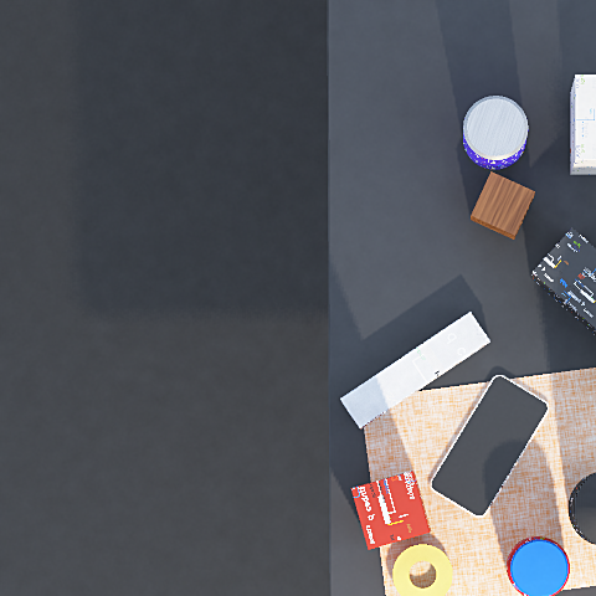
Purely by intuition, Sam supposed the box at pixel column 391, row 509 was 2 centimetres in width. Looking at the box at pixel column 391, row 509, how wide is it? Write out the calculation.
Distance from the camera: about 346.0 cm
Edges: (360, 518), (422, 500)
Size in the image = sqrt((422 - 360)^2 + (518 - 500)^2) = 65 px
Focal length: about 3140 px
True size = distance from the camera * size in the image / focal length = 346.0 * 65 / 3140 = 7.2 cm
